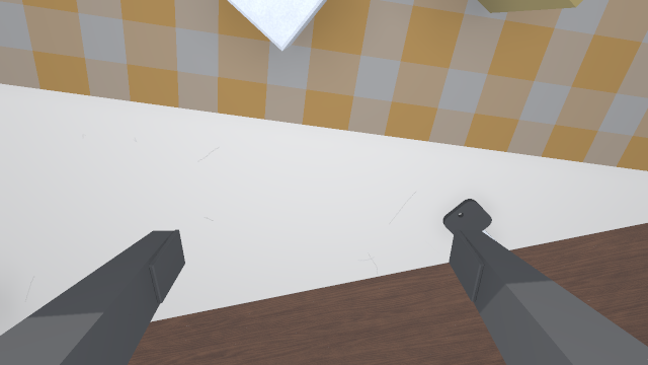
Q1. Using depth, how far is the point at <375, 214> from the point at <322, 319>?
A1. The distance is about 145.9 cm.

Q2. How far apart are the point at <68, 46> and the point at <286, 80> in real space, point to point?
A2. Somewhere around 12.6 cm.

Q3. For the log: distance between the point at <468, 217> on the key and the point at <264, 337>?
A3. 159.1 cm or so.

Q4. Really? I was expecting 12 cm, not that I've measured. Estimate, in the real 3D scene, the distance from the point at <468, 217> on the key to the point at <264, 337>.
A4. ~159.1 cm

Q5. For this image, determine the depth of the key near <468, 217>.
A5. I'd say 24.4 cm.

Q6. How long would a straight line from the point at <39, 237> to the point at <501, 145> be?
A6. I'd say 33.6 cm.

